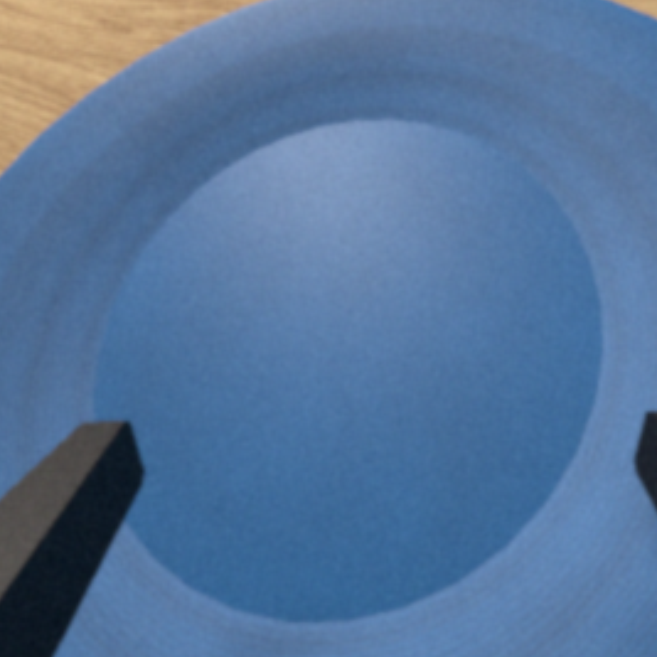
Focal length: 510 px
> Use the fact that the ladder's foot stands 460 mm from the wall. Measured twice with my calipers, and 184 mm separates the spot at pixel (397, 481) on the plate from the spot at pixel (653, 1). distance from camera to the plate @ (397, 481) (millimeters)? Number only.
123
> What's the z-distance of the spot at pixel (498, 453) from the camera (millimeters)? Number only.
117
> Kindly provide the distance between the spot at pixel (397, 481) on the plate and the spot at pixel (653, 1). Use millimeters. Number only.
184
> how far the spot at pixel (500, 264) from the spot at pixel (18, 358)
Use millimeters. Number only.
142
